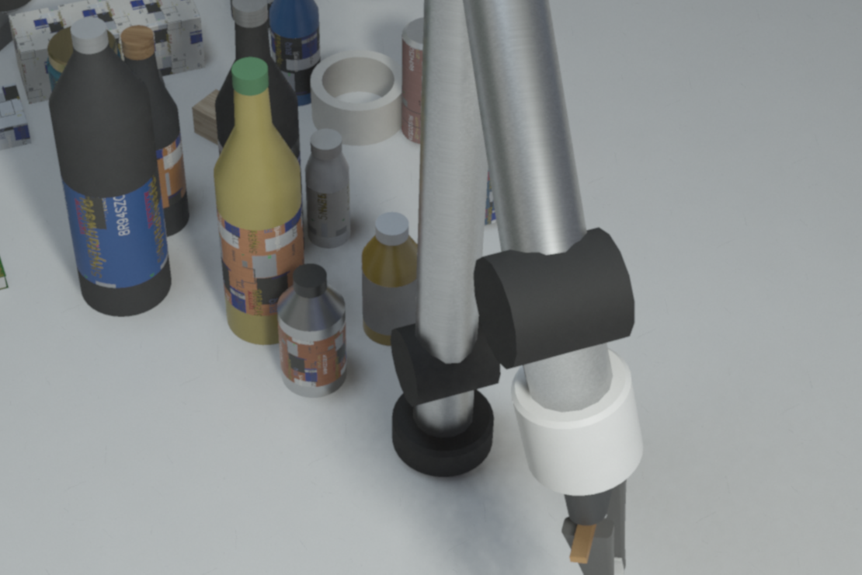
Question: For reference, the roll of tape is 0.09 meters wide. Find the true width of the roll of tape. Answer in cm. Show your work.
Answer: Real span ≈ 9.0 cm (from the question)
So the width is 9.0 cm.
